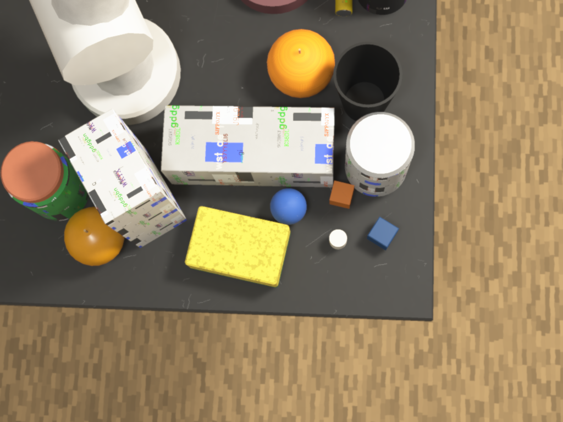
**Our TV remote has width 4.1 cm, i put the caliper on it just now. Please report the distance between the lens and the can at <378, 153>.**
97.5 cm.

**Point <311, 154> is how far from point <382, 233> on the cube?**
12.6 cm.

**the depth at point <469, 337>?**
185.9 cm.

